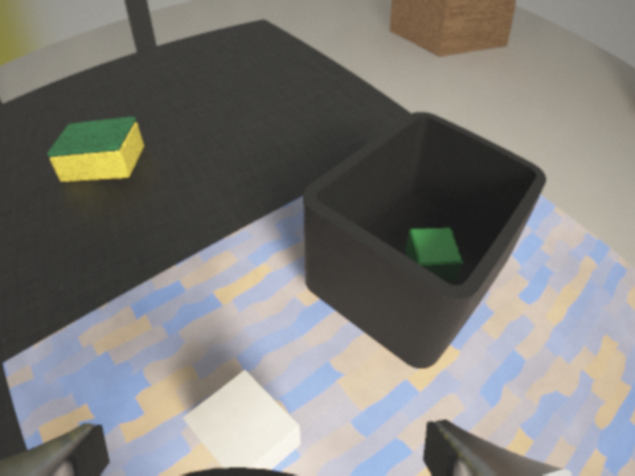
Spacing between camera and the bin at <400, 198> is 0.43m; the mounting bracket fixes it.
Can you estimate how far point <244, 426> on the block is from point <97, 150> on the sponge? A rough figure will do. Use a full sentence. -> Taking depth into account, point <97, 150> on the sponge and point <244, 426> on the block are 0.36m apart.
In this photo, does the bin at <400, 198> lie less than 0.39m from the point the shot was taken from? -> No
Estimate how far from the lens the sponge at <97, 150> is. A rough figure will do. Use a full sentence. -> The range from the camera to the sponge at <97, 150> is 0.42m.
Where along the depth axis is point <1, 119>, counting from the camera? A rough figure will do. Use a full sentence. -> Point <1, 119> has a depth from the camera of 0.59m.
